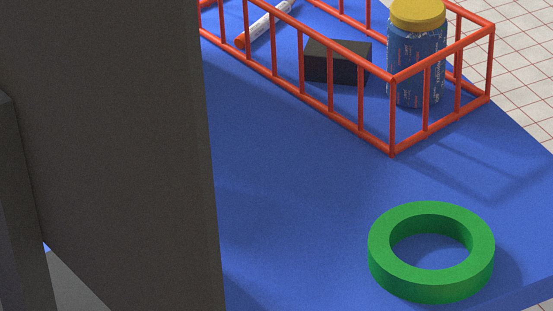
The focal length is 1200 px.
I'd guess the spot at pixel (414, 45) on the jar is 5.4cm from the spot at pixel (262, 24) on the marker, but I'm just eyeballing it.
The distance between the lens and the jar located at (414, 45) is 123.7cm.
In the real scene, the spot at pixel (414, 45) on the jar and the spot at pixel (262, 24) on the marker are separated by 24.3cm, point to point.
